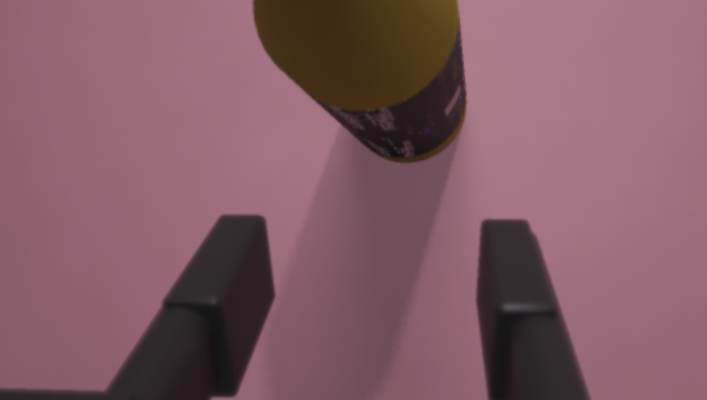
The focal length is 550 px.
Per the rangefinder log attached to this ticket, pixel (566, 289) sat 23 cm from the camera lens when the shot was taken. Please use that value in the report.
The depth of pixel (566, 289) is 23 cm.
